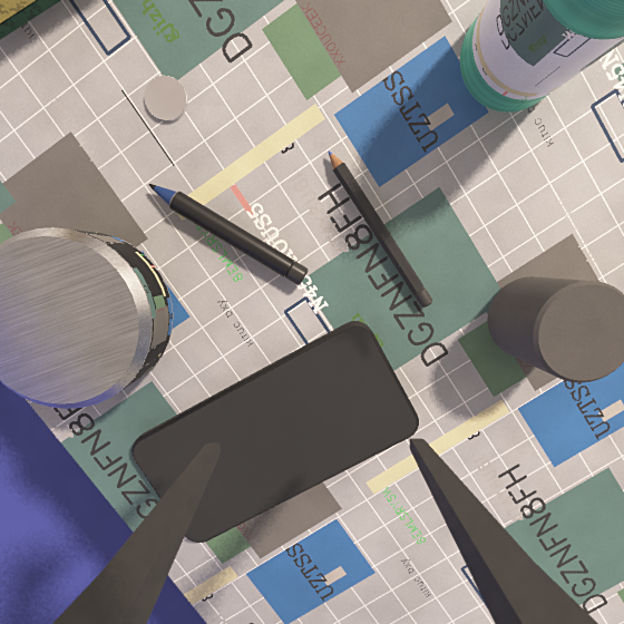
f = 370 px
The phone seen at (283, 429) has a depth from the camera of 204 mm.
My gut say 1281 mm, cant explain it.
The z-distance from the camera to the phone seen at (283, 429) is 204 mm.
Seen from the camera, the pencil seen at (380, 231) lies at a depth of 191 mm.
